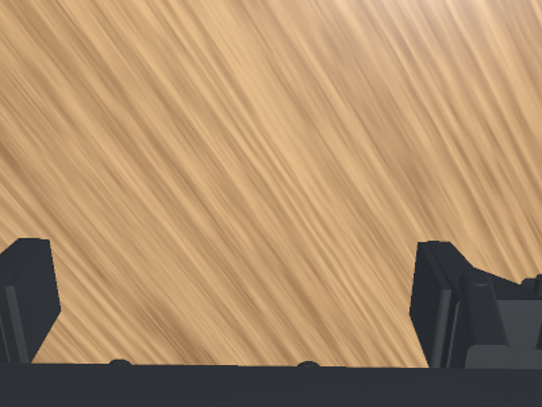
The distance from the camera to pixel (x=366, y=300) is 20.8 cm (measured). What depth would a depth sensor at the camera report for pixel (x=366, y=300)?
From what you told me, 20.8 cm.
